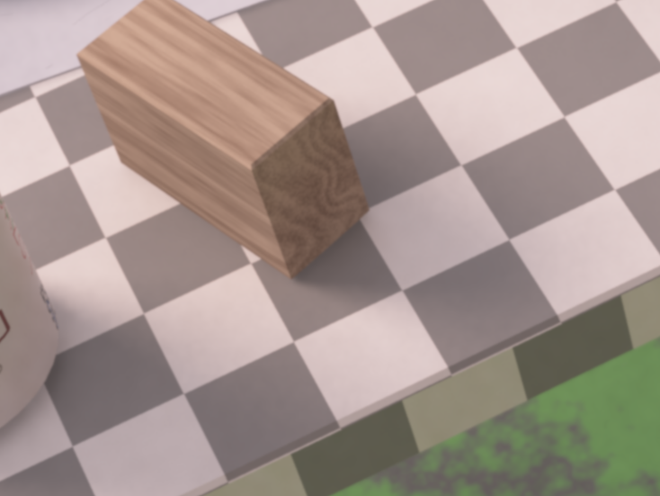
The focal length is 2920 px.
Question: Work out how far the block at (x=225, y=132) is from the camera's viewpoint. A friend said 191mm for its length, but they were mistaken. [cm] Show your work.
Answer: Actual size: about 9.4 cm
Edges: (94, 40), (357, 220)
Size in the image = sqrt((357 - 94)^2 + (220 - 40)^2) = 319 px
Distance from the camera = focal length * actual size / size in the image = 2920 * 9.4 / 319 = 86.0 cm
